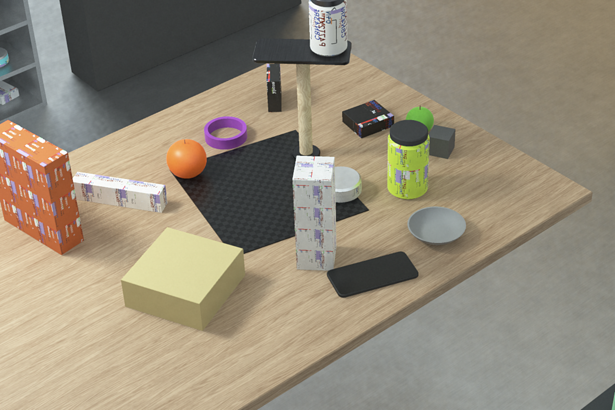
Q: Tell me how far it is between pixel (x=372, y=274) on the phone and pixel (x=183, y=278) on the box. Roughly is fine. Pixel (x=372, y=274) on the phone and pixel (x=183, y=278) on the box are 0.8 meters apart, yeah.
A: No need to estimate: it's 0.8 meters.
